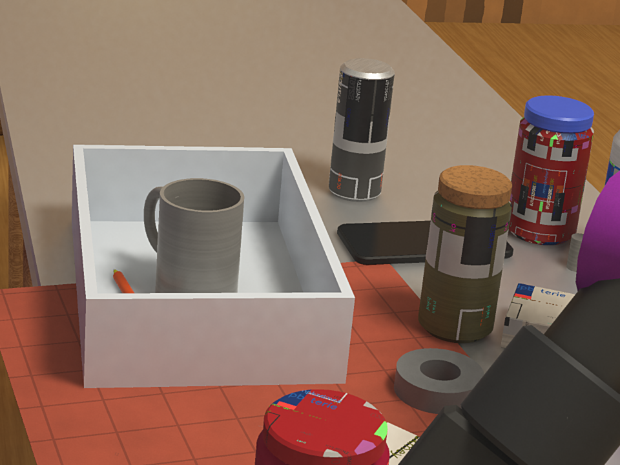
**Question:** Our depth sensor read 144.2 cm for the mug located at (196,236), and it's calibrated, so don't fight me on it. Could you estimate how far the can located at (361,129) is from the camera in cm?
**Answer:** 172.7 centimetres

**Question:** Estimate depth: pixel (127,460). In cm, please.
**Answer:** 124.1 centimetres

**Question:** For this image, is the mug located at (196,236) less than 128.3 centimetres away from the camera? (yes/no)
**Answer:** No

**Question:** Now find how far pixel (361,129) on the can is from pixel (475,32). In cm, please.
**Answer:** 341.6 centimetres

